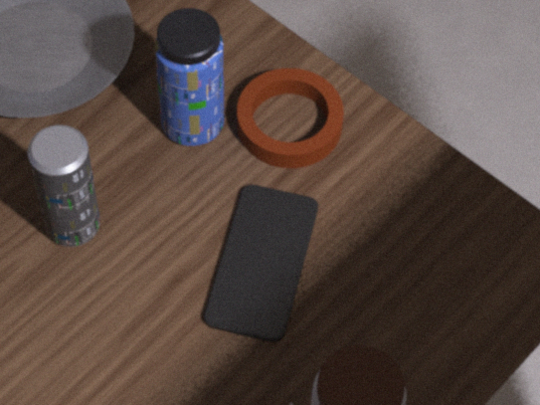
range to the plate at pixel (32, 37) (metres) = 1.4
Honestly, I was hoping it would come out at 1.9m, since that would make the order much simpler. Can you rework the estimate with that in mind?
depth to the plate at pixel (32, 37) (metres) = 1.4
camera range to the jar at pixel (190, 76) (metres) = 1.2
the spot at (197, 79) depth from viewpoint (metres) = 1.3
